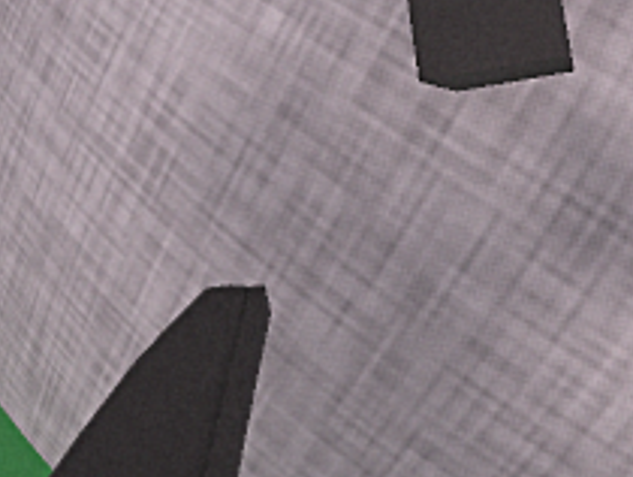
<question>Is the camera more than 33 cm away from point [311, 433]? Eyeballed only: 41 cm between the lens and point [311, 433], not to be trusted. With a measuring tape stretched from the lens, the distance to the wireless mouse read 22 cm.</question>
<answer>no</answer>
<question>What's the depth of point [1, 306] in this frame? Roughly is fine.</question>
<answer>34 cm</answer>
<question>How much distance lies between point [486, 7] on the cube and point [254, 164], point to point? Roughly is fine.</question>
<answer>12 cm</answer>
